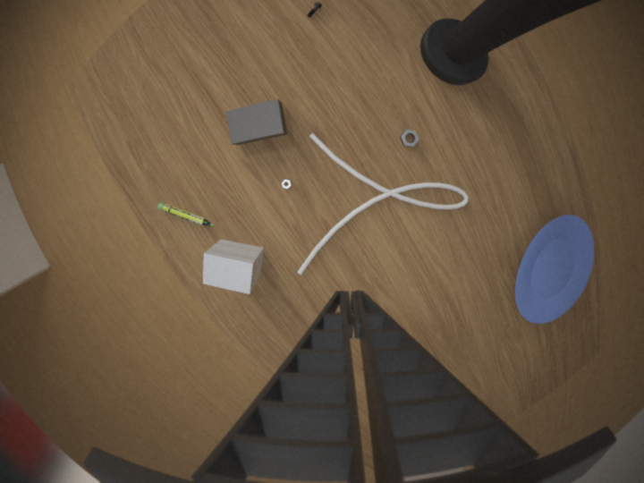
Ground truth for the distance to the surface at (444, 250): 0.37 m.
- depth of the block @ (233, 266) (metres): 0.32
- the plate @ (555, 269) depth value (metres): 0.371
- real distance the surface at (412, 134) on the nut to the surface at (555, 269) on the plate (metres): 0.331
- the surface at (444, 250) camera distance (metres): 0.37
